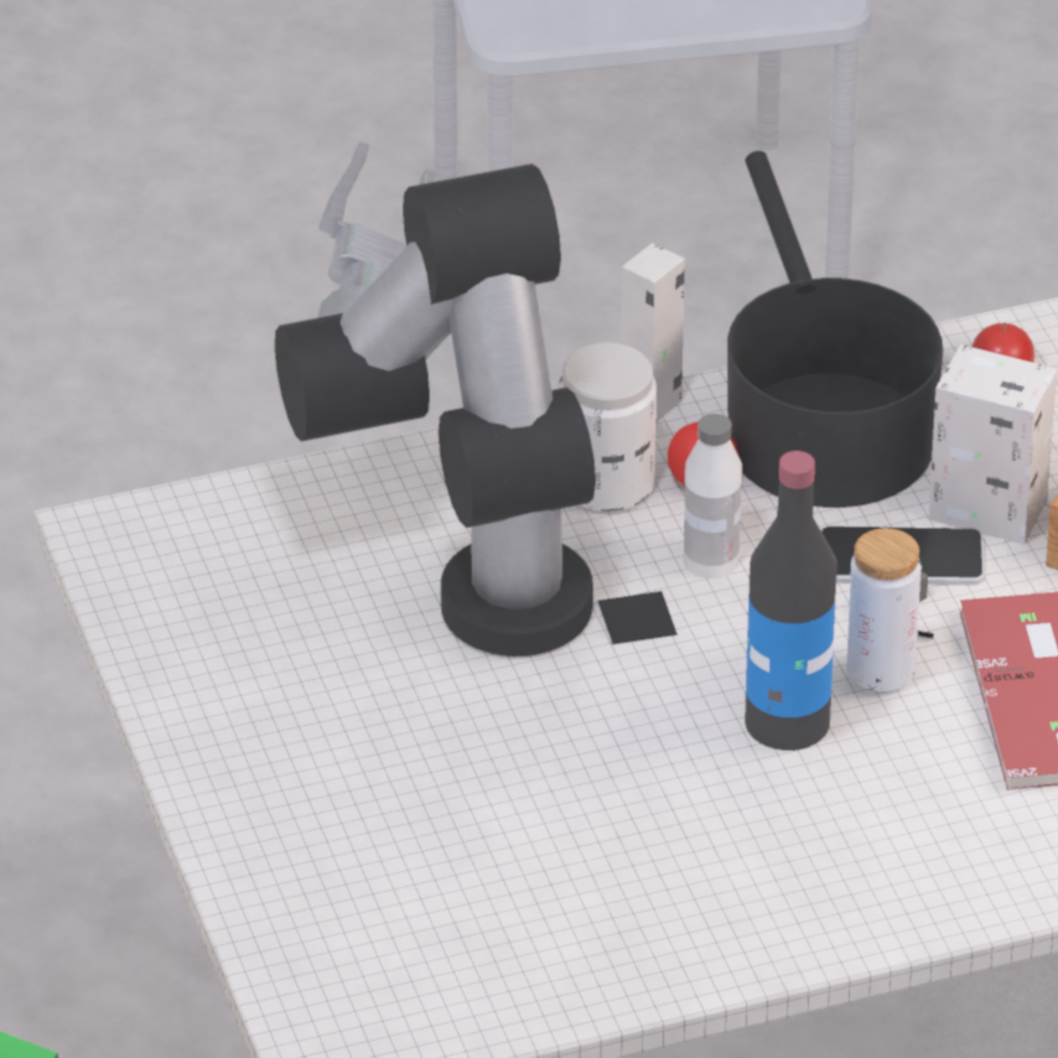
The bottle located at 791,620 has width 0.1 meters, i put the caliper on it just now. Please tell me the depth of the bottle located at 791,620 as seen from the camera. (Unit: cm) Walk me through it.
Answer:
Real size = 10.0 cm (your figure)
Opposite edges: (748, 599), (836, 602)
Apparent size = sqrt((836 - 748)^2 + (602 - 599)^2) = 88 px
Focal length: about 6170 px
Distance from the camera = focal length * real size / apparent size = 6170 * 10.0 / 88 = 701.1 cm
